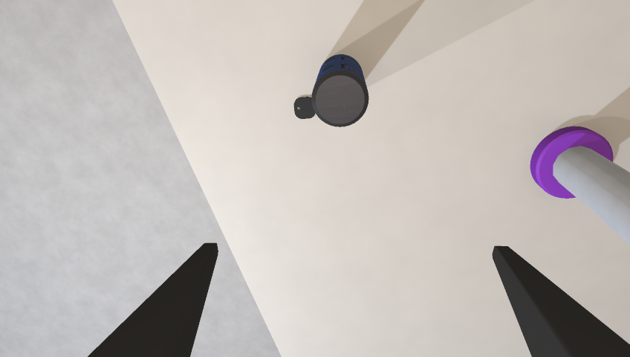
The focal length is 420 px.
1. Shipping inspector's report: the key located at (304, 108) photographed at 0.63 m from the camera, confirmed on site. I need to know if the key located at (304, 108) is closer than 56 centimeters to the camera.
No
